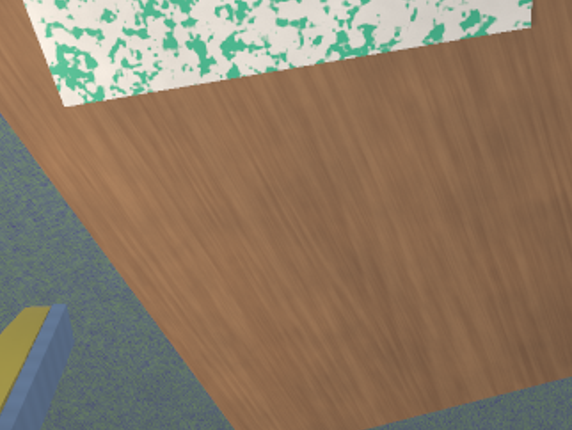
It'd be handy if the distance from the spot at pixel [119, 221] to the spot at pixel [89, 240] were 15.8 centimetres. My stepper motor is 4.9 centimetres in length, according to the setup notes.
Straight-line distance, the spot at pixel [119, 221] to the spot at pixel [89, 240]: 122.7 centimetres.
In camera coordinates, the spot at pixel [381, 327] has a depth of 51.8 centimetres.
